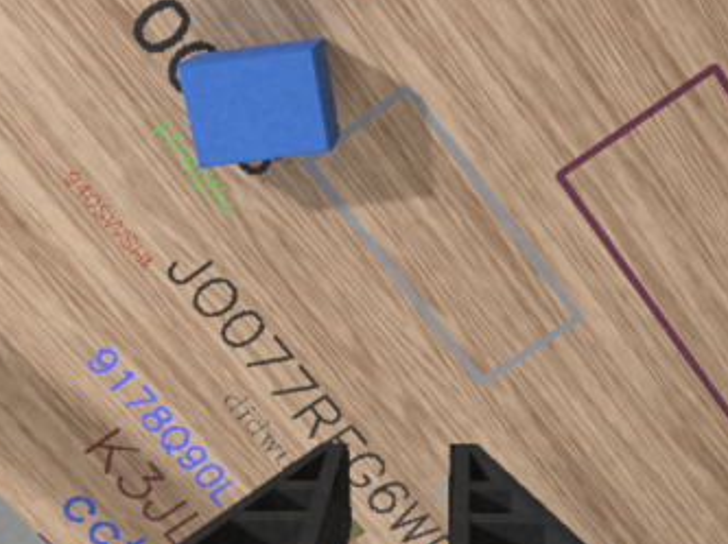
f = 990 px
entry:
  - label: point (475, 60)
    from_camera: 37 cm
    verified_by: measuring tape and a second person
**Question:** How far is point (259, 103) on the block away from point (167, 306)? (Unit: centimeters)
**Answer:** 10.5 cm

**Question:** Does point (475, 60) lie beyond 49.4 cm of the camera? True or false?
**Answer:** False

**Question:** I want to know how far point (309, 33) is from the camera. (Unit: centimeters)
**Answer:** The depth is 37.2 cm.

